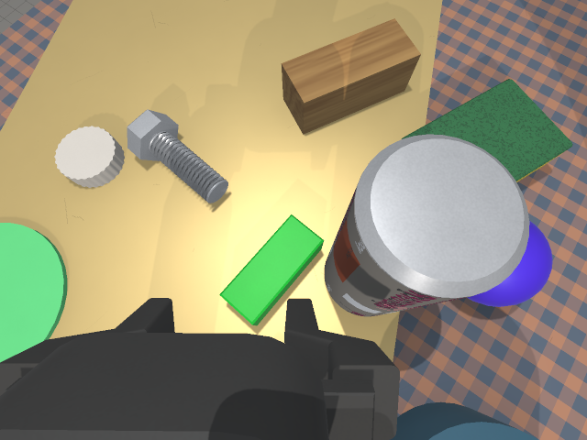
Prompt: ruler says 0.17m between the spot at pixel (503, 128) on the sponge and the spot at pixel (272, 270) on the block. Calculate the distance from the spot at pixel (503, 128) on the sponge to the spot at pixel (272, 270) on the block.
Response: 0.17m

